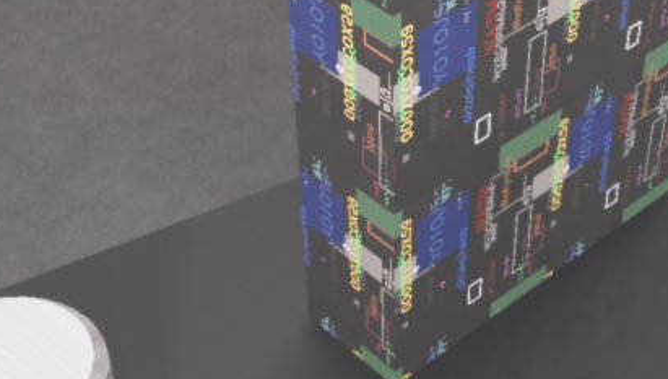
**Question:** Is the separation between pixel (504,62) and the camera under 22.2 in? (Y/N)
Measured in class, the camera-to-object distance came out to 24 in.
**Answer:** N

